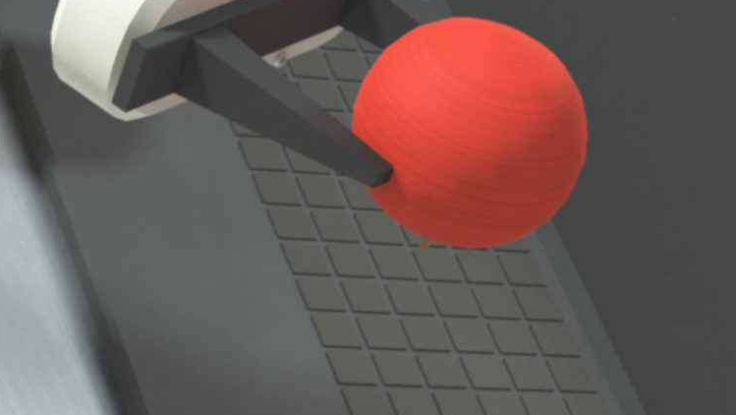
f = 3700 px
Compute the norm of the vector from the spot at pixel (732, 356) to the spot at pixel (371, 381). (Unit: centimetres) 13.5 centimetres
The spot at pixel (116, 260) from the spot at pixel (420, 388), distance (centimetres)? 12.2 centimetres
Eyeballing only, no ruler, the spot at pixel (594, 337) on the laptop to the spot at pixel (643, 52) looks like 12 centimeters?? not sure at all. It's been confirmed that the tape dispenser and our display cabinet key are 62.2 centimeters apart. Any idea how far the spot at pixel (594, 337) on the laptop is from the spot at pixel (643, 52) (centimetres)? 11.6 centimetres
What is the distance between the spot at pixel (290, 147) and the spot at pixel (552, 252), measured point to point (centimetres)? 47.8 centimetres
